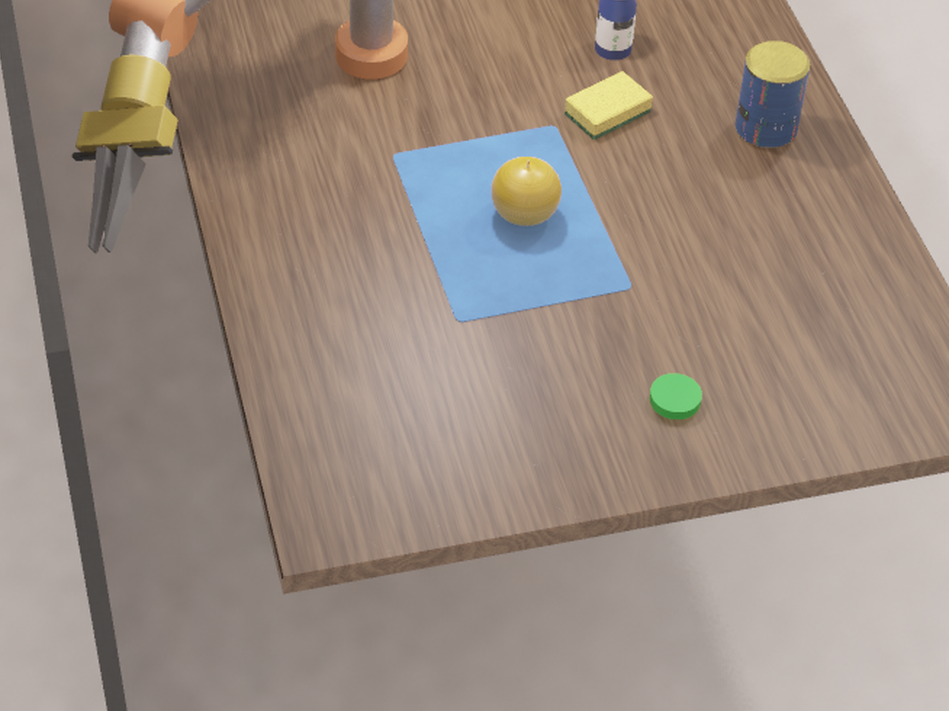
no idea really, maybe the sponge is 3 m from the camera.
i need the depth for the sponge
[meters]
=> 2.52 meters
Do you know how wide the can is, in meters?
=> 0.07 meters
